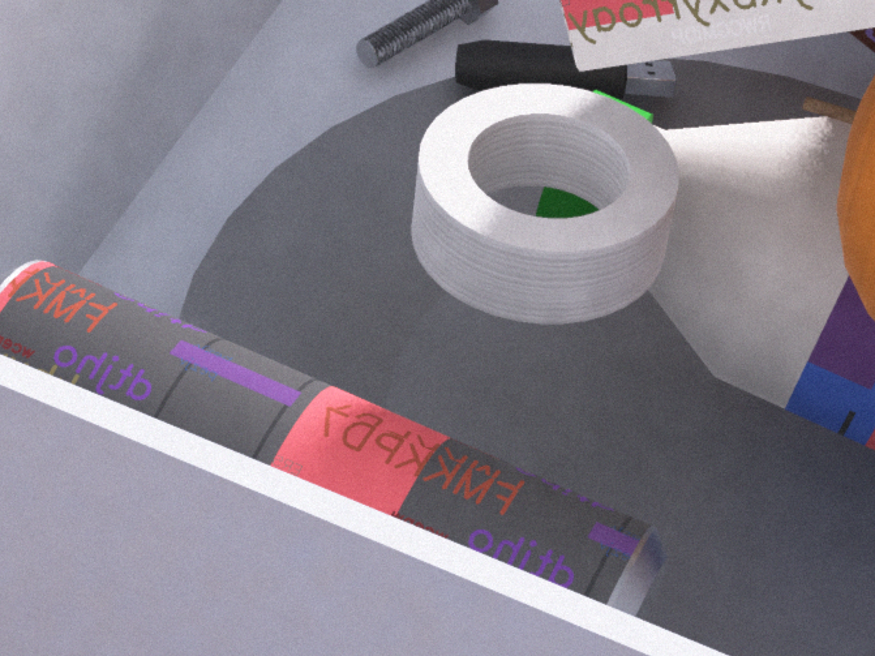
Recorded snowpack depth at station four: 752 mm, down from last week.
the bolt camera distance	669 mm
